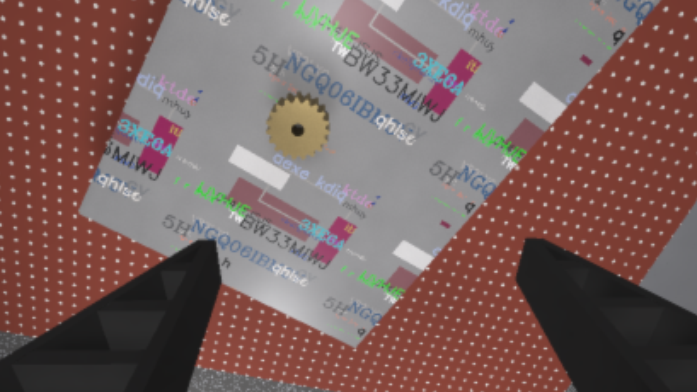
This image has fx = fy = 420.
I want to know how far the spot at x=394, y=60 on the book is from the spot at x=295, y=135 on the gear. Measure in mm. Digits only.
53

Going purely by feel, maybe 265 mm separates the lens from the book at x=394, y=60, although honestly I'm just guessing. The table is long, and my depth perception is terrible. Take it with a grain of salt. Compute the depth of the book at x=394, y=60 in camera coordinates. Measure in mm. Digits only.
179

